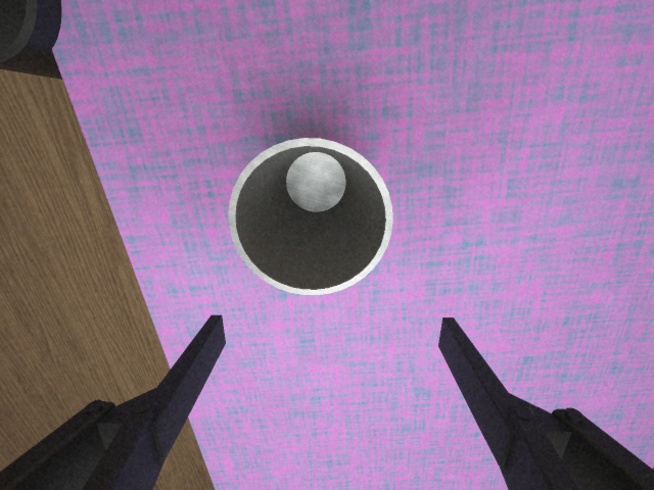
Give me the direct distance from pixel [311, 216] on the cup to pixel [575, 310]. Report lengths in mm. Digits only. 253
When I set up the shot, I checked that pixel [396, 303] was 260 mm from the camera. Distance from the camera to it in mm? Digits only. 260
